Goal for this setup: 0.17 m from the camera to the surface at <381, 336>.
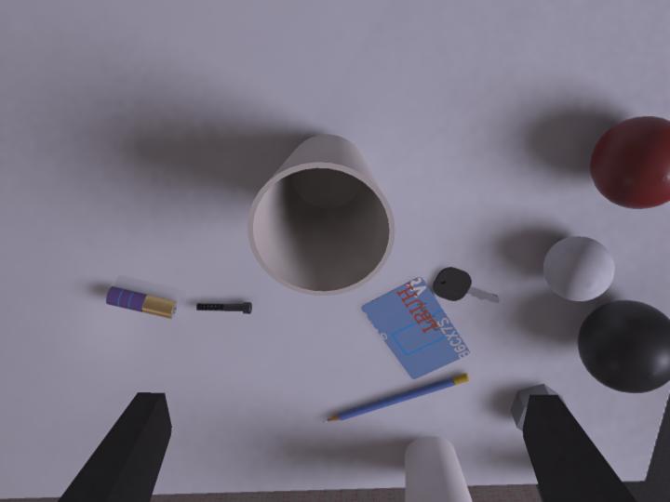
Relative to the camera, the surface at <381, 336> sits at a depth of 0.43 m.
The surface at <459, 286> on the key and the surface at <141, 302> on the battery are 0.241 m apart.
